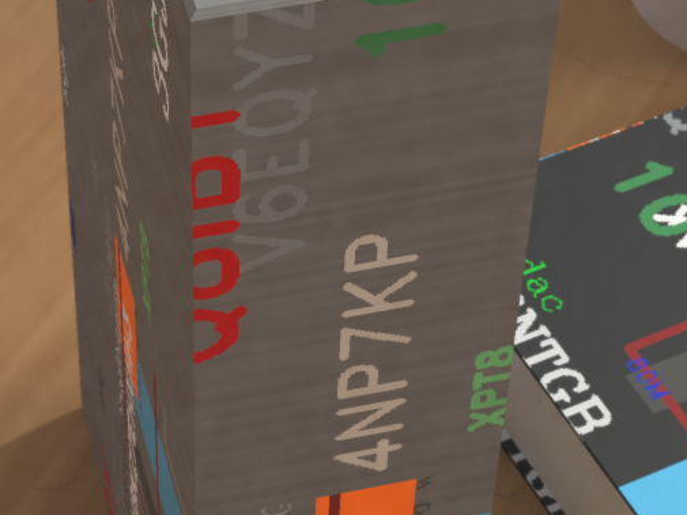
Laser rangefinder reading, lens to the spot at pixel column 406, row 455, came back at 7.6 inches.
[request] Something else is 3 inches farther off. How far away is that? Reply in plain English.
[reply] That would be 10.6 inches.
